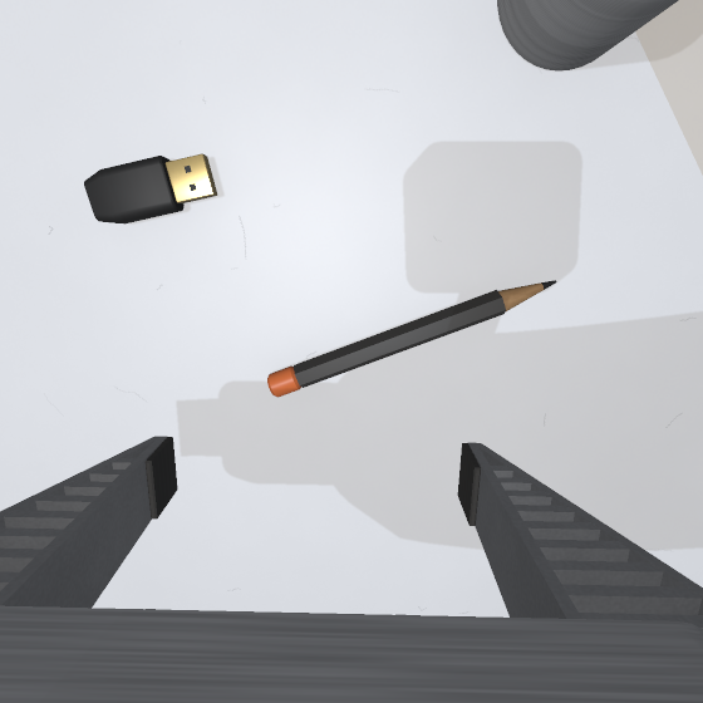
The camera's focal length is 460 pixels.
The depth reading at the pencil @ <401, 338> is 15.1 centimeters.
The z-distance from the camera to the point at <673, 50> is 13.7 centimeters.
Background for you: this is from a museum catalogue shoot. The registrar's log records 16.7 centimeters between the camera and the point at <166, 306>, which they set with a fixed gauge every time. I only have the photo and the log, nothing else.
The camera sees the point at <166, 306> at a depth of 16.7 centimeters.
